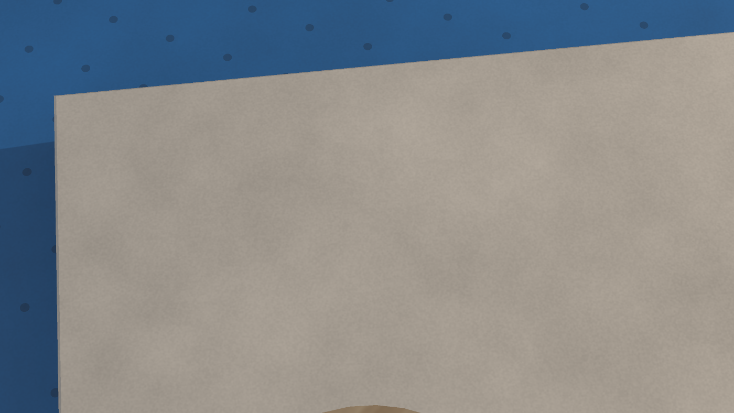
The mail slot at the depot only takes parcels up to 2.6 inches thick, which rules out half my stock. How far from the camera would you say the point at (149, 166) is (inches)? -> 14.9 inches.
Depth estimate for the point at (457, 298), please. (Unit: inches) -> 14.2 inches.
